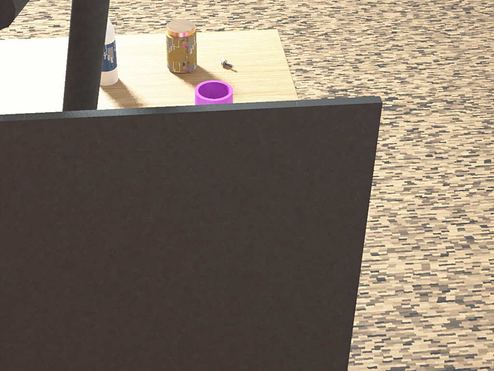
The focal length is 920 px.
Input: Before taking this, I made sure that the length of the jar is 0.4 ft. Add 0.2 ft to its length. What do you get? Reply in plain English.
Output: Going by the figure you gave, it's 0.6 ft.
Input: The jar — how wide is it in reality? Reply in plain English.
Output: 0.2 ft wide.
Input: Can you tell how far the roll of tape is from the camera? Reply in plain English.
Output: Depth: 6.6 ft.
